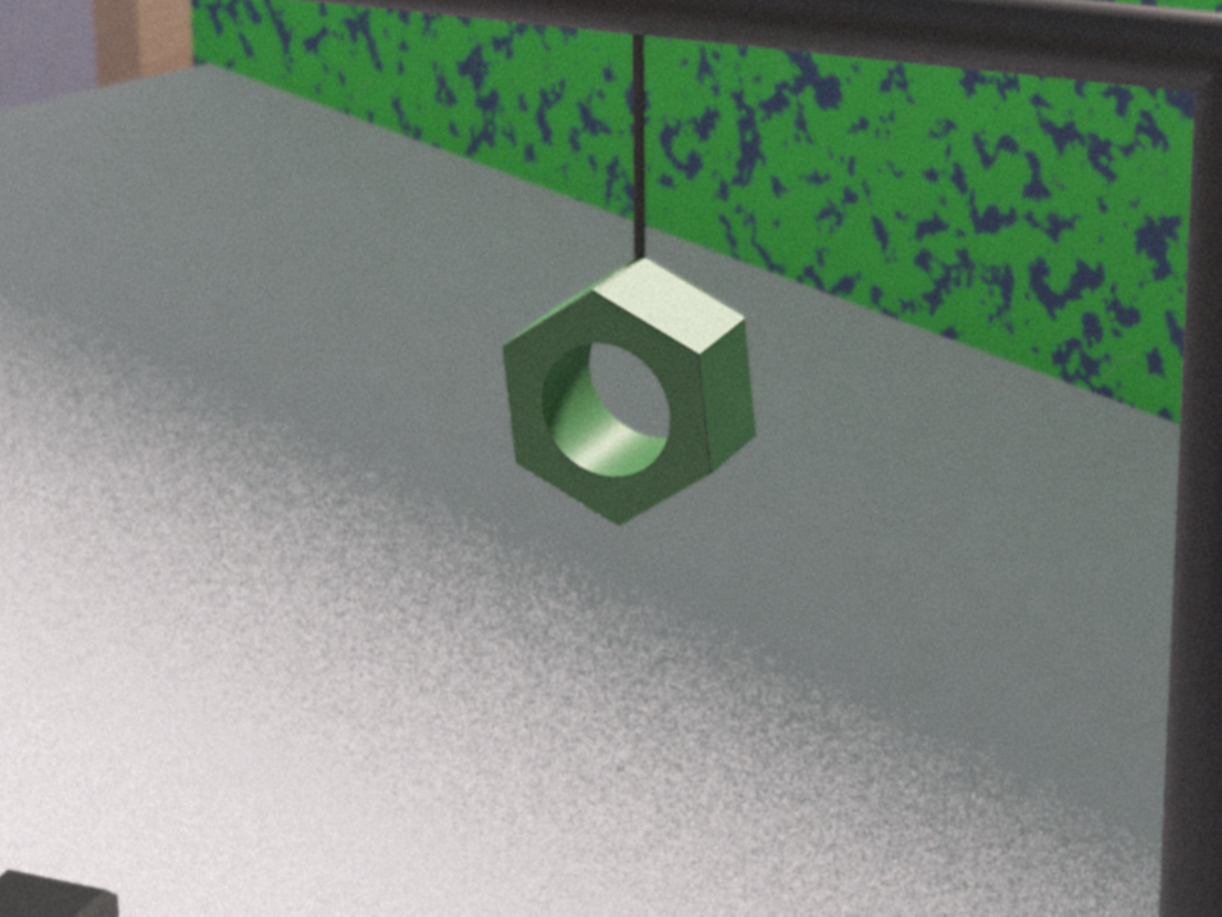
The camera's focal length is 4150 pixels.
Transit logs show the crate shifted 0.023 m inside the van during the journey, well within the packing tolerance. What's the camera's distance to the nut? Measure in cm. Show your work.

Real span ≈ 4.8 cm
Opposite edges: (516, 463), (744, 321)
Apparent span = √((744 − 516)² + (463 − 321)²) = 269 px
Depth = focal length × real span ÷ apparent span = 4150 × 4.8 ÷ 269 = 74.1 cm
